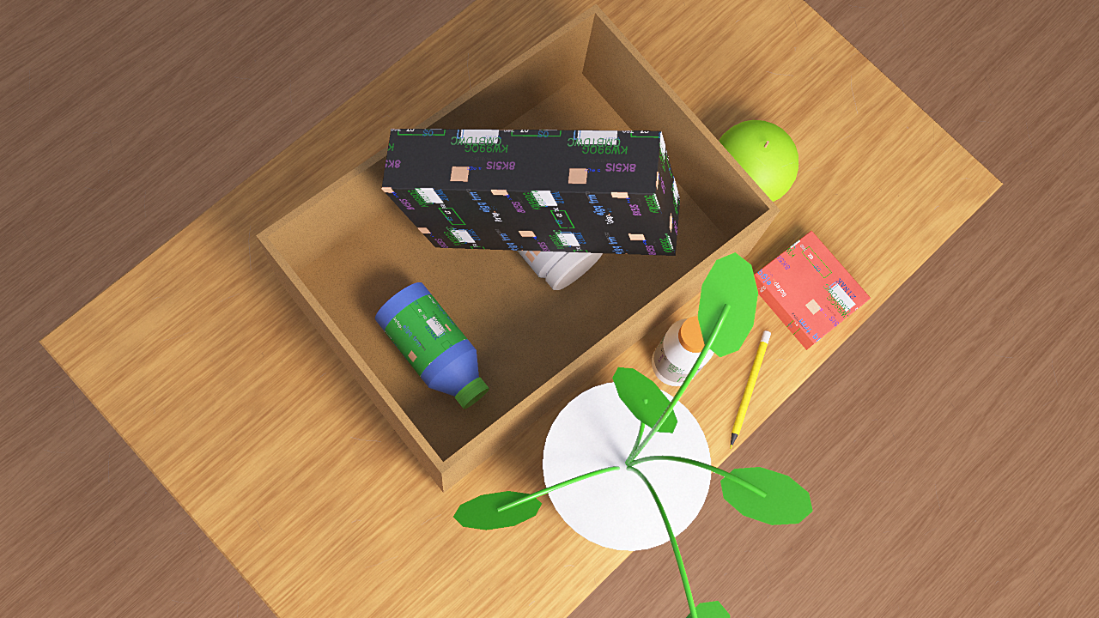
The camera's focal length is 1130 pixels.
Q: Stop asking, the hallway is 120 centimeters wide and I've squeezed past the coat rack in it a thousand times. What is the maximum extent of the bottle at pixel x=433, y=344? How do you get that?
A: Distance from the camera ≈ 102.3 cm
Opposite edges: (394, 296), (477, 400)
Size in pixels = √((477 − 394)² + (400 − 296)²) = 133 px
Actual size = distance from the camera × size in pixels ÷ focal length = 102.3 × 133 ÷ 1130 = 12.0 cm
